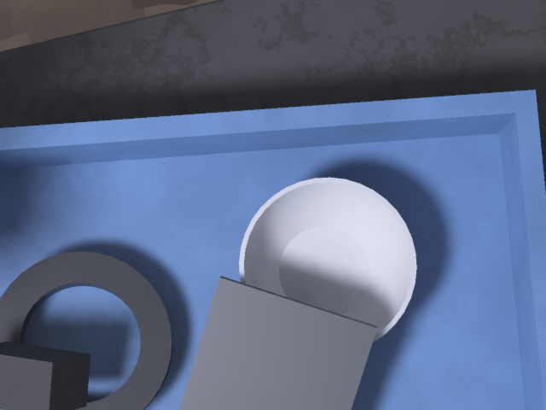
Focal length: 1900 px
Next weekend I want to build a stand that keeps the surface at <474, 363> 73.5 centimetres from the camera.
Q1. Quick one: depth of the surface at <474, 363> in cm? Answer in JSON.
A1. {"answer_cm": 122.3}

